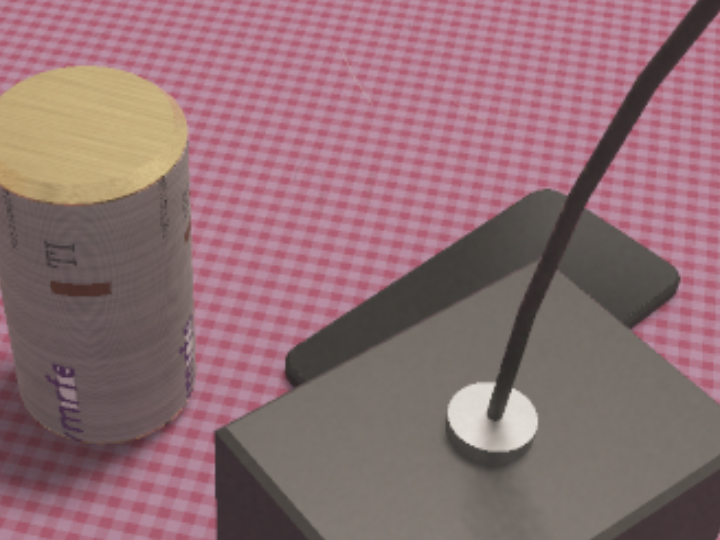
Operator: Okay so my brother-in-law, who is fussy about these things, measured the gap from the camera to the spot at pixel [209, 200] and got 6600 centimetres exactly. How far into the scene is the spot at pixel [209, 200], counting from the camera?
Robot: About 57.4 centimetres, going by the photo. Is 6600 centimetres a typo?
